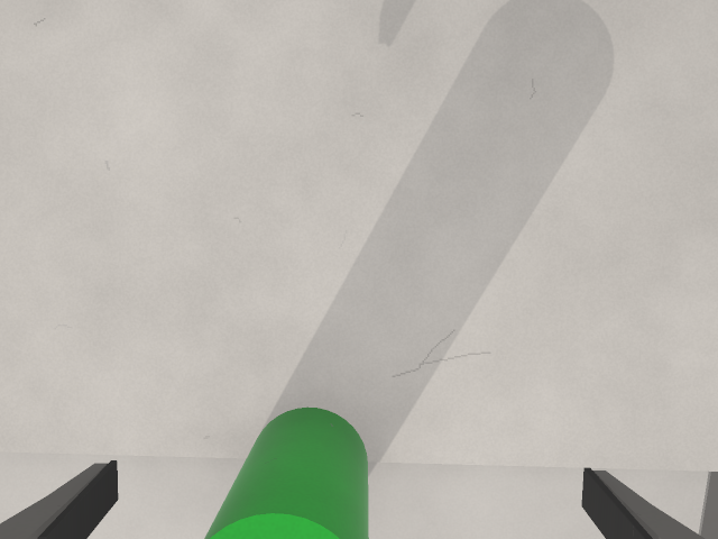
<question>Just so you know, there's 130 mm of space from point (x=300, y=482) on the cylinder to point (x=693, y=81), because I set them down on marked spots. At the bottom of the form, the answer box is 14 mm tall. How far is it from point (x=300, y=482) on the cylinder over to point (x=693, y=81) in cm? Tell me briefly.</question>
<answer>That's given as 13 centimeters.</answer>
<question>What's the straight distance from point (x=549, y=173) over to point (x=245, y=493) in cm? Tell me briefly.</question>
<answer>It comes to 10.1 centimeters.</answer>
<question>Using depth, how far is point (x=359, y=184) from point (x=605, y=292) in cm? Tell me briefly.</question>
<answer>It comes to 6.6 centimeters.</answer>
